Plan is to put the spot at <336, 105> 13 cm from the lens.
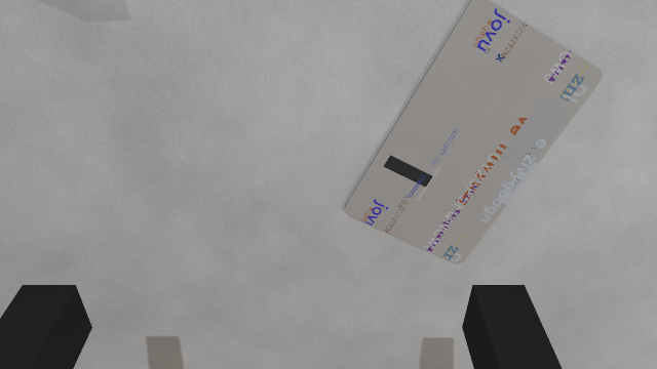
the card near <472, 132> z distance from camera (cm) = 17.4
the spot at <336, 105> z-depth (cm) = 16.8
